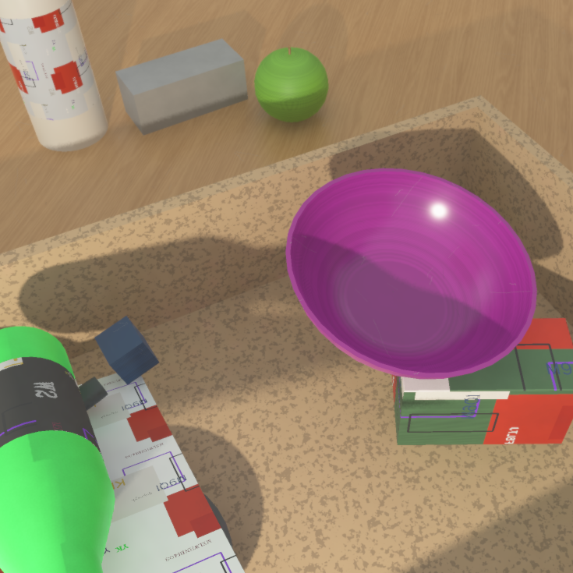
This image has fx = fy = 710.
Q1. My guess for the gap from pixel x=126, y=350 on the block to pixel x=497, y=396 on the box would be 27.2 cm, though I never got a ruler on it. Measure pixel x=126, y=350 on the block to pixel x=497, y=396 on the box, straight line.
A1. 24.8 cm

